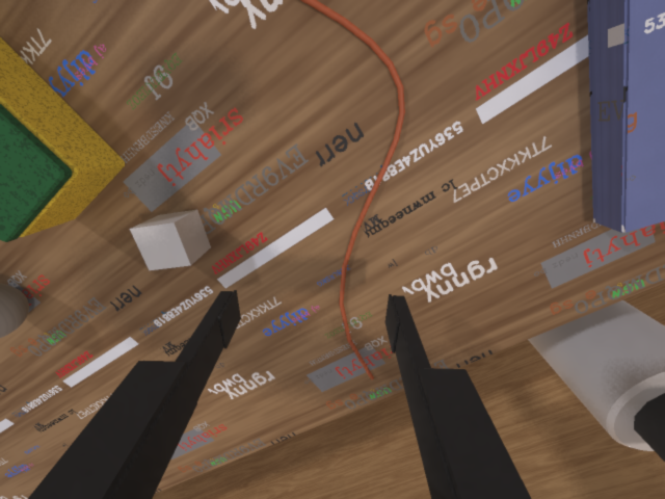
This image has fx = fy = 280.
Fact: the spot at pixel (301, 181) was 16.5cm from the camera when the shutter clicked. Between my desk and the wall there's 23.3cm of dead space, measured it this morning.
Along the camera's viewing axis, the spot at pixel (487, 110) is 14.6cm out.
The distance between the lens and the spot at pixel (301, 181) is 16.5cm.
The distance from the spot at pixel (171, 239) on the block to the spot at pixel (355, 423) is 61.2cm.
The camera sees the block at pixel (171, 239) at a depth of 15.5cm.
